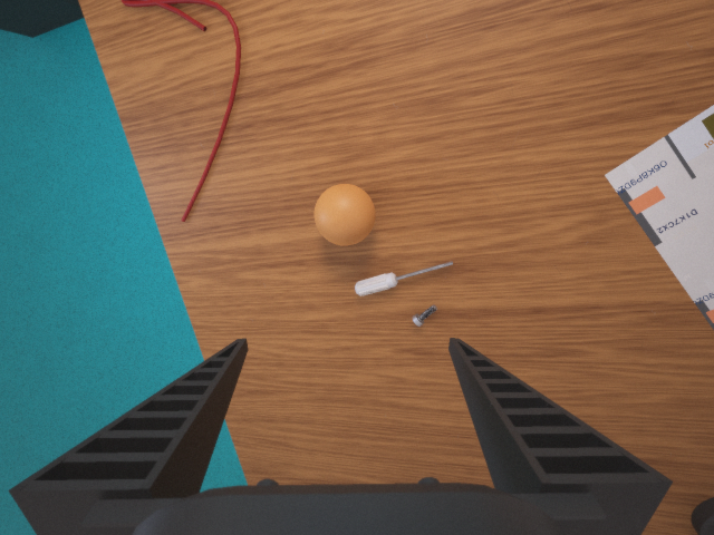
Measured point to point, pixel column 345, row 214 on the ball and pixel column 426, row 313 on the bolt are 16.3 centimeters apart.
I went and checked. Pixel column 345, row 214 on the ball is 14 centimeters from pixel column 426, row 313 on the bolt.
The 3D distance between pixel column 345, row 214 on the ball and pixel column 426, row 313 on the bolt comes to 14 centimeters.
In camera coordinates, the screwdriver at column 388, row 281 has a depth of 33.8 centimeters.
